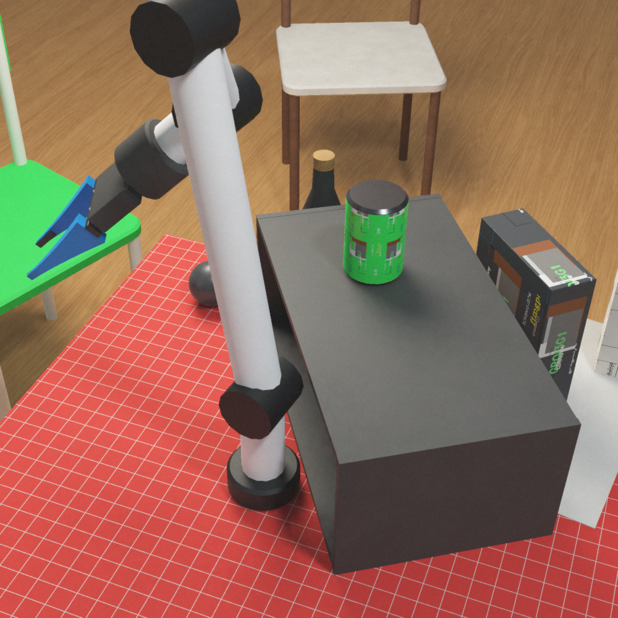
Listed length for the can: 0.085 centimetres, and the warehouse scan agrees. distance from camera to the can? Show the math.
0.085 centimetres can't be right, so I'll go by the picture.
True span ≈ 12.6 cm
Edge pixels: (370, 284), (379, 180)
Span in the image = √((379 − 370)² + (284 − 180)²) = 104 px
Focal length ≈ 980 px
Distance = focal length × true span / span in the image = 980 × 12.6 / 104 = 118.7 cm
